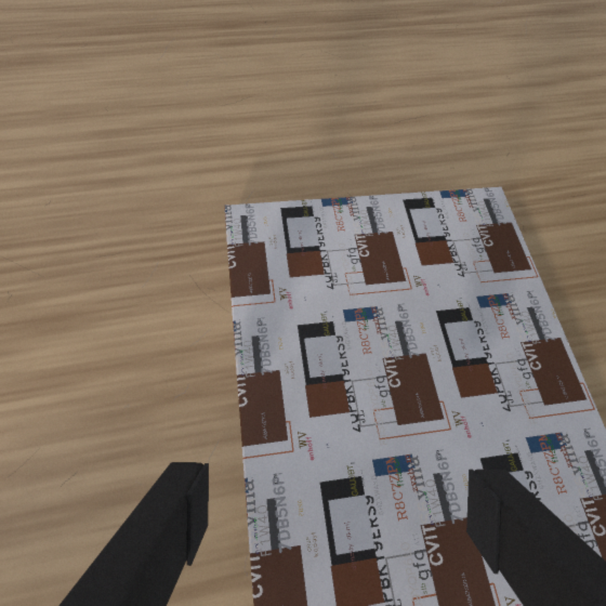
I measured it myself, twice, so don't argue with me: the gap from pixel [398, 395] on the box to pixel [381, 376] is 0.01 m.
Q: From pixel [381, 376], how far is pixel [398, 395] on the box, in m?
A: 0.01 m
